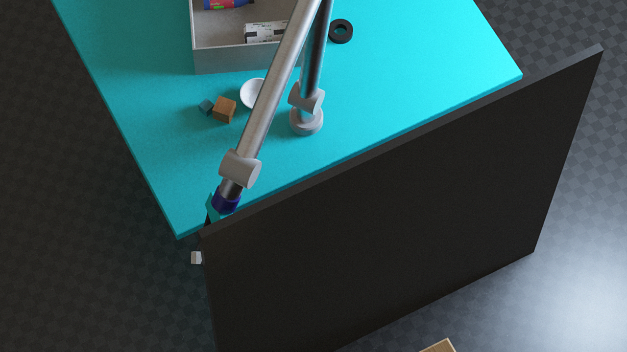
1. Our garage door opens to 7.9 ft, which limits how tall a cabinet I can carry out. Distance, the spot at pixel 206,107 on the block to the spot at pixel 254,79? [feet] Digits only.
0.4
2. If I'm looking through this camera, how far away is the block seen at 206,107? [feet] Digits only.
11.8
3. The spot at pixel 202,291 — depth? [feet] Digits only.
13.6
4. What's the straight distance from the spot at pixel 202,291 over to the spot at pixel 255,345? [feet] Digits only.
1.5
